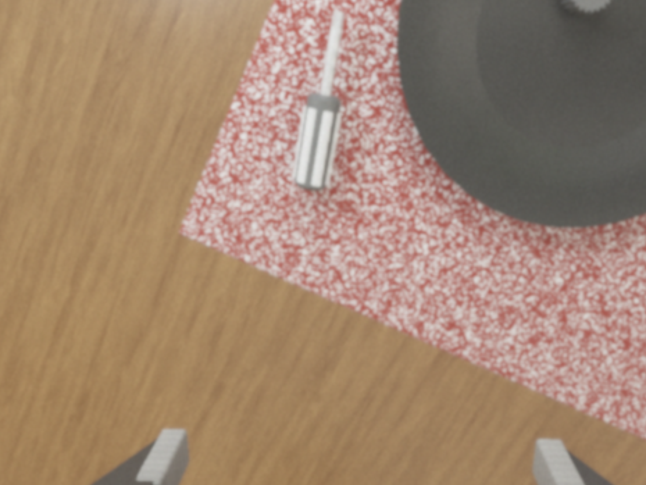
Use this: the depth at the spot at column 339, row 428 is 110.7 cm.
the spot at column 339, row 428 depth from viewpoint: 110.7 cm
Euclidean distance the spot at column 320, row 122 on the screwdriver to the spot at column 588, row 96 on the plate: 17.1 cm
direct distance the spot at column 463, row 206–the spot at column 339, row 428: 83.2 cm
